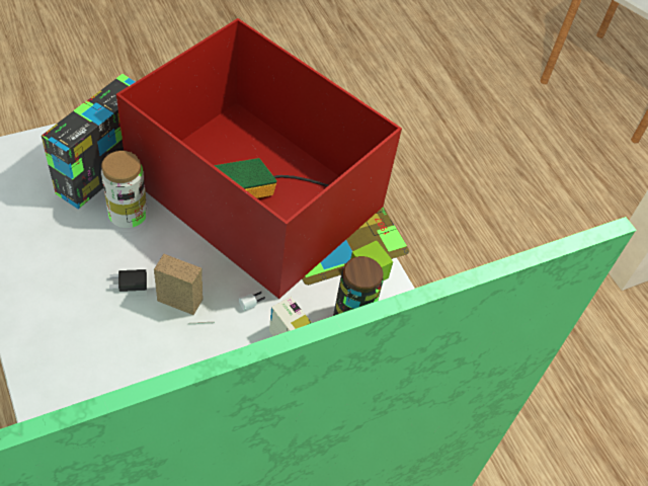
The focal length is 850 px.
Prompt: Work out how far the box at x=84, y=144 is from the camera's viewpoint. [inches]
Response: Approximately 59.3 inches

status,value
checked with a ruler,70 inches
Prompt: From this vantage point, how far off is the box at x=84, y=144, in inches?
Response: 70 inches

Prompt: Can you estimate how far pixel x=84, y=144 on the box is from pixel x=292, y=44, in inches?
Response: Approximately 76.5 inches

